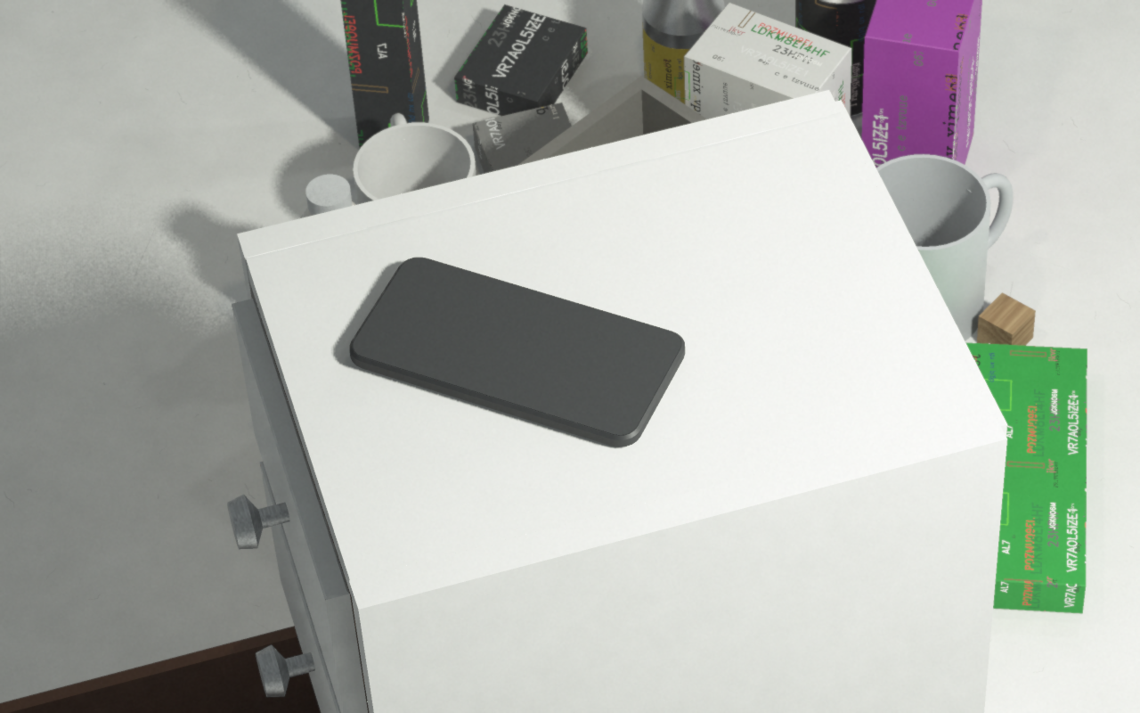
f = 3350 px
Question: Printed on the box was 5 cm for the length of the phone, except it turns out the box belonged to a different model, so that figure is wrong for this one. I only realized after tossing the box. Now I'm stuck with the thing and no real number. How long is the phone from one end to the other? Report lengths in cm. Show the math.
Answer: Distance from the camera ~ 163.0 cm
Edges: (373, 305), (663, 395)
Size in the image = sqrt((663 - 373)**2 + (395 - 305)**2) = 304 px
True size = distance from the camera * size in the image / focal length = 163.0 * 304 / 3350 = 14.8 cm
